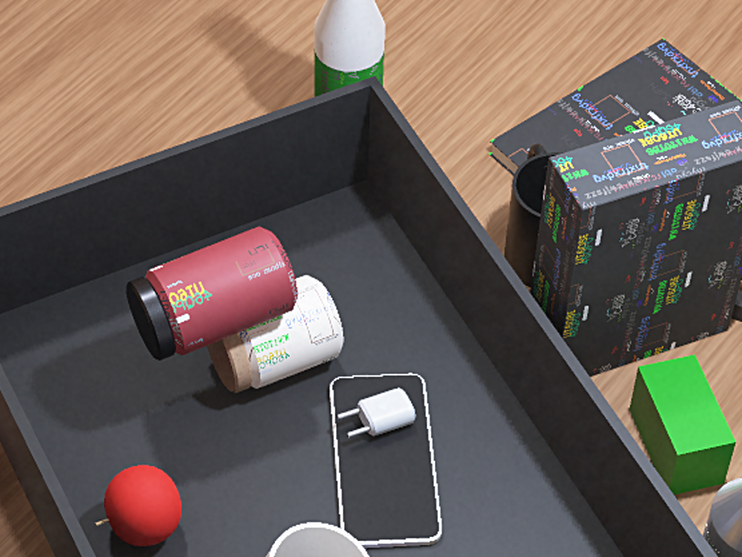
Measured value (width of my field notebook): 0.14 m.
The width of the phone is 0.08 m.
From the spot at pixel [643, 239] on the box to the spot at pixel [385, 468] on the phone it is 0.27 m.
